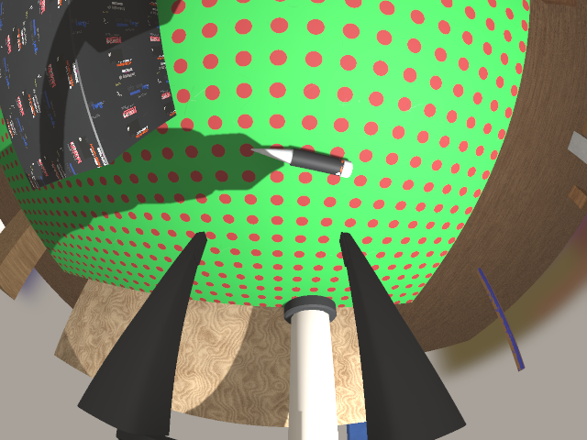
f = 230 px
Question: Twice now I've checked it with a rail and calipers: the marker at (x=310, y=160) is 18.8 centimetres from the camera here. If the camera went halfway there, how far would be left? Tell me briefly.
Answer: That comes to 9.4 centimetres.

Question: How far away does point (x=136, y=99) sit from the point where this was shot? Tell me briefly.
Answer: 11.4 centimetres from the camera.

